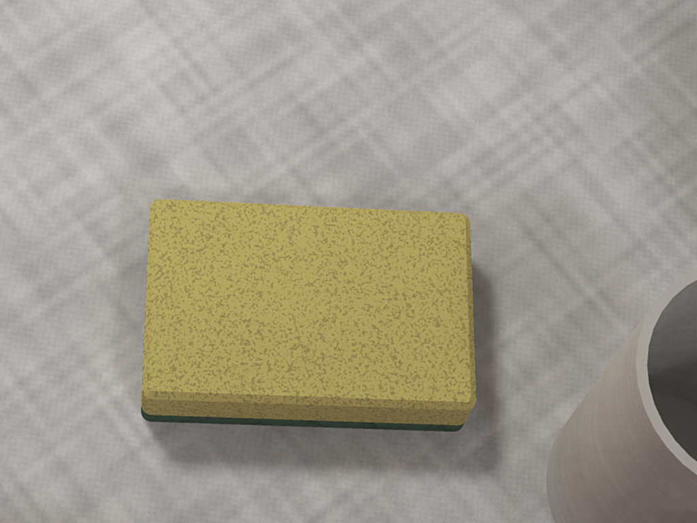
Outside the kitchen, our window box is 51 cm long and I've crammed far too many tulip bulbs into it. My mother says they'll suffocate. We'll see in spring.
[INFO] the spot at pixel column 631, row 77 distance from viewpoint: 65 cm
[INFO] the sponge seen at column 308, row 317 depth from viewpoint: 57.3 cm
